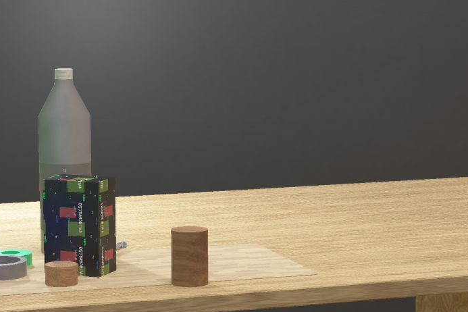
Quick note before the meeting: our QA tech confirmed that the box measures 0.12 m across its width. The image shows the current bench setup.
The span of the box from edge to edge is 0.12 m.
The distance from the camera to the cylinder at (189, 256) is 2.77 m.
